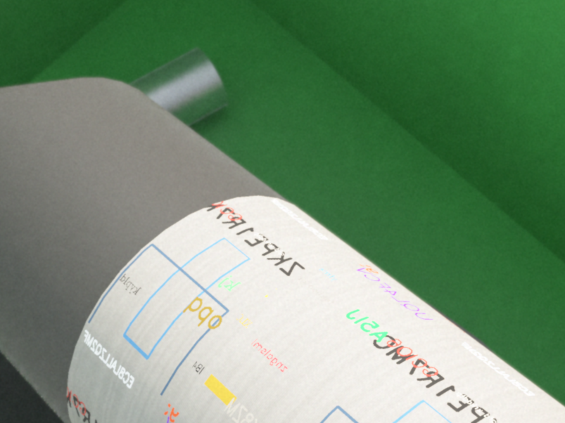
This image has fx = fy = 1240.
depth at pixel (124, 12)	54.7 cm.
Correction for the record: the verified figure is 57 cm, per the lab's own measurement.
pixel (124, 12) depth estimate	57 cm.
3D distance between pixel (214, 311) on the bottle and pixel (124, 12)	29.3 cm.
